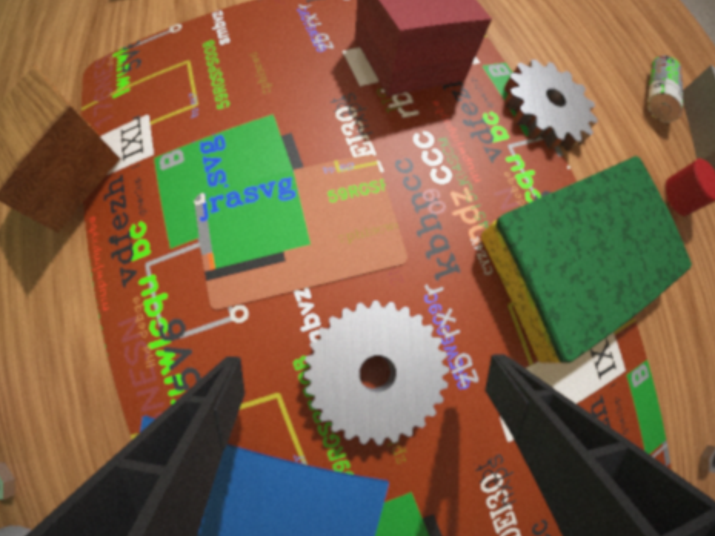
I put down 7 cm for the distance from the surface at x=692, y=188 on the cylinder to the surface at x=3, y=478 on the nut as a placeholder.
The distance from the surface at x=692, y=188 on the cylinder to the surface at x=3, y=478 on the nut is 41 cm.
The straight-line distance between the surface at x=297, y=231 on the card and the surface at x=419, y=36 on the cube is 10 cm.
